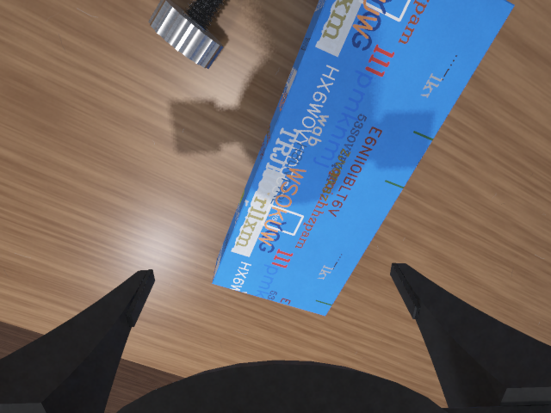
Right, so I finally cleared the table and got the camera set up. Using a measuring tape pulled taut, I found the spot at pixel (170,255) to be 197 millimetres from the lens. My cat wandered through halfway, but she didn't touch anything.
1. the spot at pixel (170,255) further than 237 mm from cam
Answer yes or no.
No
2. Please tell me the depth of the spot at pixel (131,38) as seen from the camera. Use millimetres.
147 mm
